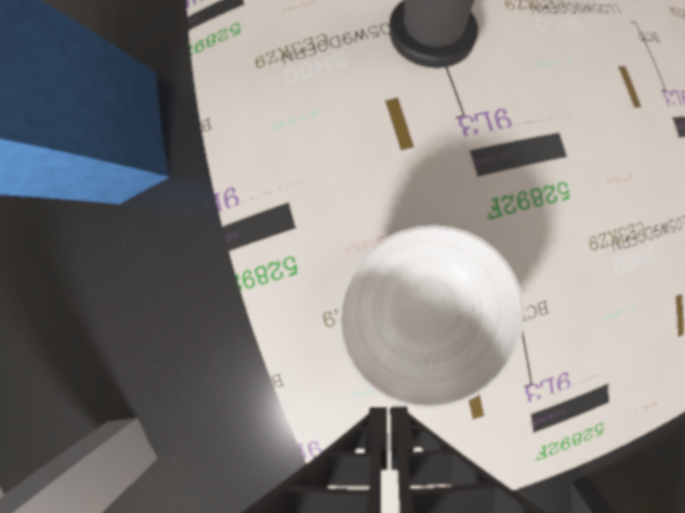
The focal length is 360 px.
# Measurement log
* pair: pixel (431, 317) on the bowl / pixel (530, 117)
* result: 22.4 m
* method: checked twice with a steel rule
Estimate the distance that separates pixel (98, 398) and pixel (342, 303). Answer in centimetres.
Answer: 193.8 cm
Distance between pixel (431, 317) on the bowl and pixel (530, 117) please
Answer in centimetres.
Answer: That 22.4 m doesn't fit this picture. I'd estimate 22.4 cm.
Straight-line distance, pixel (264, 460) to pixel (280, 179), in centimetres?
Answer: 144.3 cm
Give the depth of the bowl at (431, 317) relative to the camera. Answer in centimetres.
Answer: 32.2 cm
